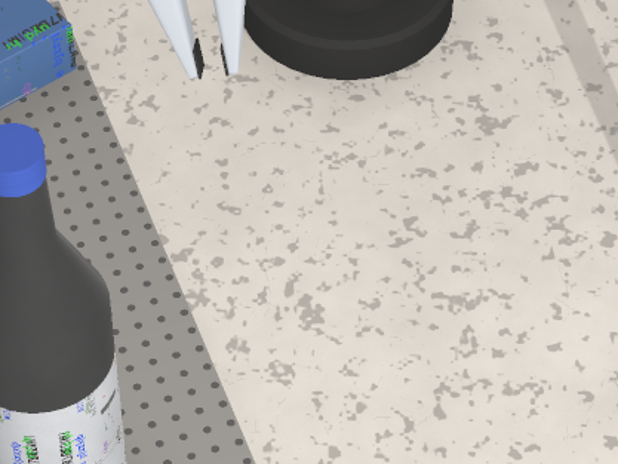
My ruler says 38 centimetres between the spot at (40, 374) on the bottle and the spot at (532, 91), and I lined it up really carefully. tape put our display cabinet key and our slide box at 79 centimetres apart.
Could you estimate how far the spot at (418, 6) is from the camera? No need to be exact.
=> 121 centimetres
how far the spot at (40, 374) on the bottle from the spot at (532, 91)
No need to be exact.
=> 38 centimetres
